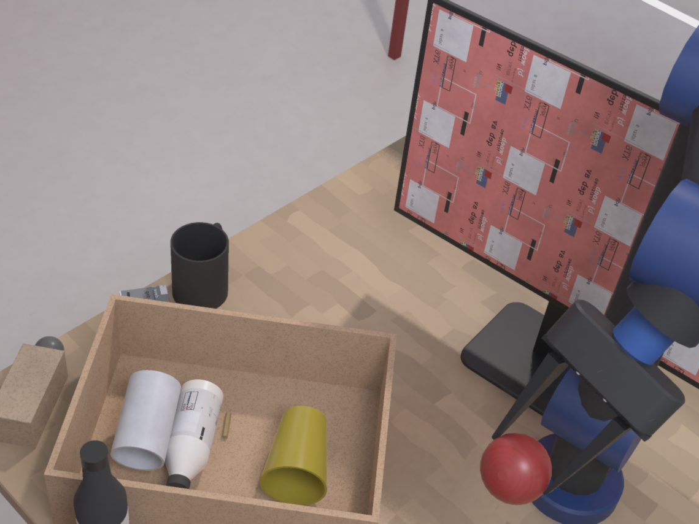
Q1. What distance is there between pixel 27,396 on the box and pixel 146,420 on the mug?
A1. 183 millimetres

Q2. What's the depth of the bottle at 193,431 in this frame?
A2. 1382 millimetres

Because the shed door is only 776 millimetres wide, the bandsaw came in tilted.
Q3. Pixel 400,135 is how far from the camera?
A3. 3285 millimetres

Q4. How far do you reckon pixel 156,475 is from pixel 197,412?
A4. 99 millimetres

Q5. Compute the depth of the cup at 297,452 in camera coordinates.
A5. 1344 millimetres

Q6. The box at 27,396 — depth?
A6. 1404 millimetres

